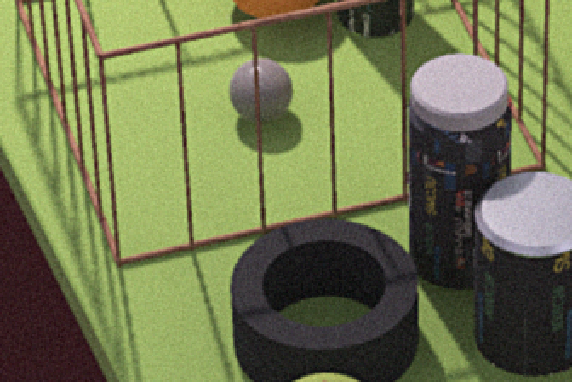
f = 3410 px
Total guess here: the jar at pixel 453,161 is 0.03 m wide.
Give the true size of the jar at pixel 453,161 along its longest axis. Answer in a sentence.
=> My estimate is 0.15 m.
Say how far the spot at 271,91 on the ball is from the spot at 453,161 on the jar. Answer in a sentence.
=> I get 0.21 m.
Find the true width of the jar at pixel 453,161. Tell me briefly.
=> Something like 0.06 m.
